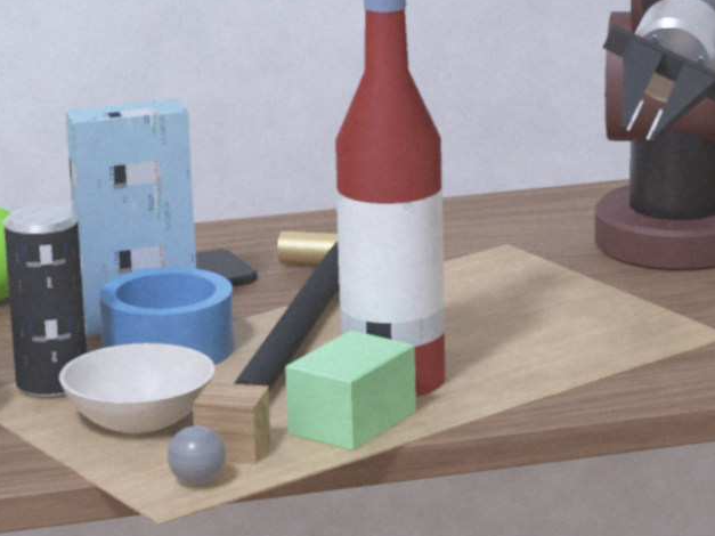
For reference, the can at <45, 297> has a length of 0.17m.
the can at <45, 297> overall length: 0.17m
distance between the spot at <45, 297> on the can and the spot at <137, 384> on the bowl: 0.11m
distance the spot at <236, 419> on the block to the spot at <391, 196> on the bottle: 0.23m
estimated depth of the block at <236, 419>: 2.21m
